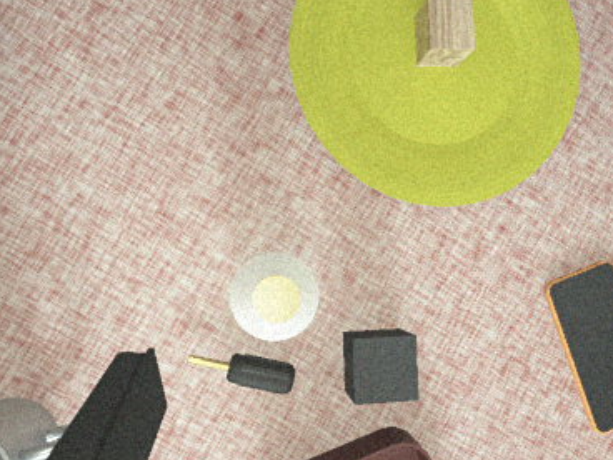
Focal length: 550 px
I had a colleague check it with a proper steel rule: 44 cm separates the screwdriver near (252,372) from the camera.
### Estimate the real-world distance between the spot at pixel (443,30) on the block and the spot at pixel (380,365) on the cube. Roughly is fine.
27 cm

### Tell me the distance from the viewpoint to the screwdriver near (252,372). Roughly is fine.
The depth is 44 cm.

